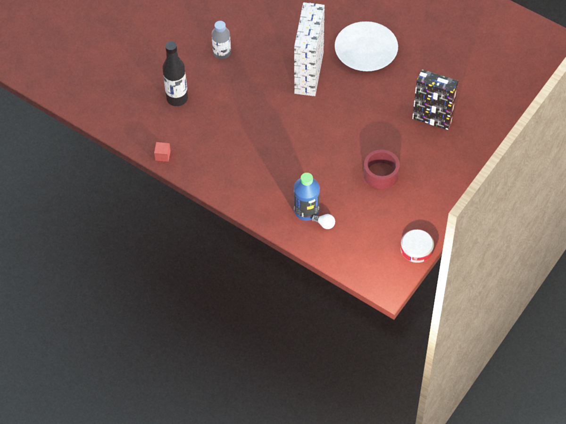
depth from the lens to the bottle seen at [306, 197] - 12.5 feet.
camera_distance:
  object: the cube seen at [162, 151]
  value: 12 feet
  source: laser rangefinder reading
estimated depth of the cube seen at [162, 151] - 12 feet.
